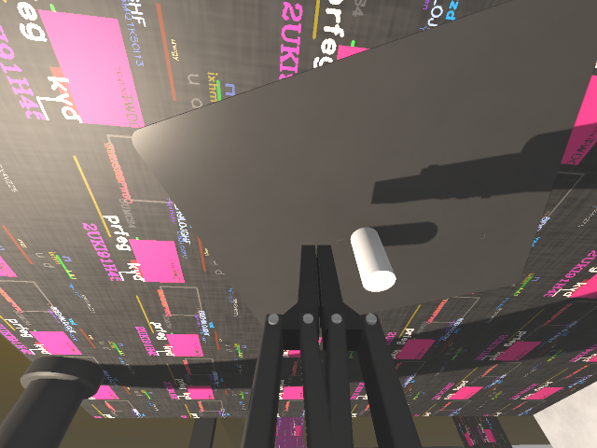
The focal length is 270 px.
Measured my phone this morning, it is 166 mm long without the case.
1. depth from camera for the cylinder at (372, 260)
About 196 mm
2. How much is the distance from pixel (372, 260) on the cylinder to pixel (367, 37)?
About 140 mm
